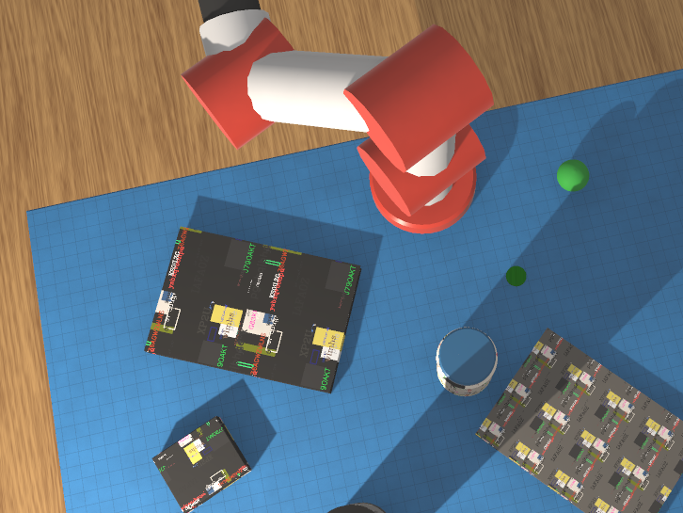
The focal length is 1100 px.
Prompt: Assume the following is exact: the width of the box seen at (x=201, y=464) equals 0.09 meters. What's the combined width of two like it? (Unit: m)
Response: That would be 0.18 meters.

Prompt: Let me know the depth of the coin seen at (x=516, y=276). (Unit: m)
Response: Seen from the camera, the coin seen at (x=516, y=276) lies at a depth of 1.38 meters.

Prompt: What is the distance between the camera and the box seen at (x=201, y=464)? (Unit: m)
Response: Along the camera's viewing axis, the box seen at (x=201, y=464) is 1.29 meters out.

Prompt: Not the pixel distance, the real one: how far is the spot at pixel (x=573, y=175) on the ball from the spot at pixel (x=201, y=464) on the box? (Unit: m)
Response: The direct distance between the spot at pixel (x=573, y=175) on the ball and the spot at pixel (x=201, y=464) on the box works out to 0.57 meters.

